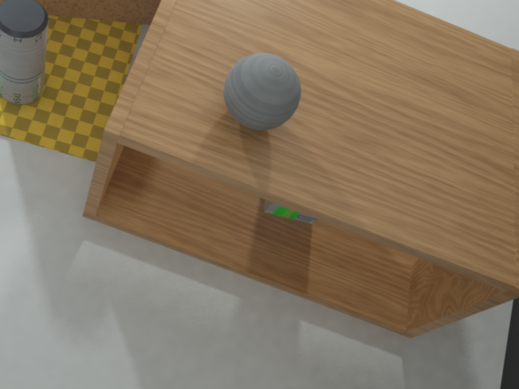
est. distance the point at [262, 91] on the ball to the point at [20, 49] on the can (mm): 269
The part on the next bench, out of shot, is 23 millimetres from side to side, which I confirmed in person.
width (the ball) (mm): 64
